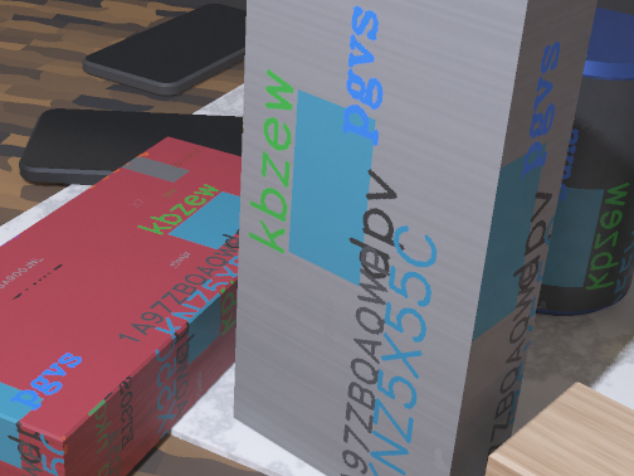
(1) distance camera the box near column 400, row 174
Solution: Approximately 0.29 m
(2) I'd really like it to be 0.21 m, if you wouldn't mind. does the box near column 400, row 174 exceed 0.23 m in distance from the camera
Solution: Yes
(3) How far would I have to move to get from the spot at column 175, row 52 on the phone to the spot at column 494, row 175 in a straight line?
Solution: Approximately 0.43 m
